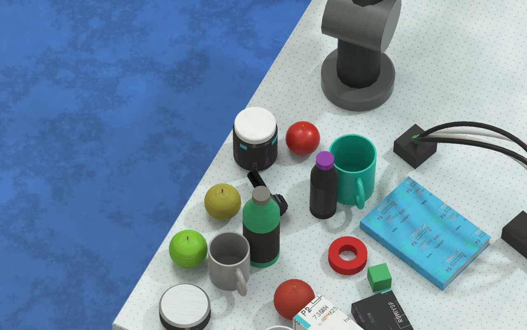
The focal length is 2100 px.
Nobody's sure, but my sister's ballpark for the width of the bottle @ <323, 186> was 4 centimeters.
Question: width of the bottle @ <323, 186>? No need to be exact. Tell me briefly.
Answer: About 5 centimeters across.

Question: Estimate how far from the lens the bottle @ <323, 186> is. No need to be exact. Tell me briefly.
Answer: 350 centimeters.

